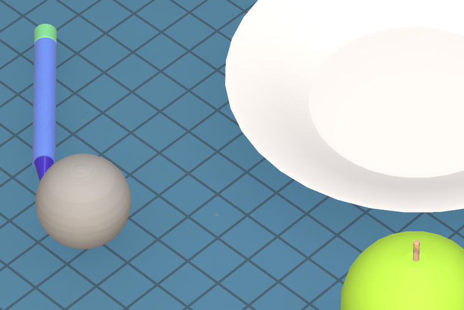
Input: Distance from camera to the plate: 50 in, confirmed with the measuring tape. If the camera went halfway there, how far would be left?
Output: It works out to 25 in.
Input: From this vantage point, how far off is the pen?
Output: The depth is 49.2 in.
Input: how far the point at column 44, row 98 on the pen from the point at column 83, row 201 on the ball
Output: Straight line: 3.5 in.
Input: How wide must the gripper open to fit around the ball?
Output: 1.5 in
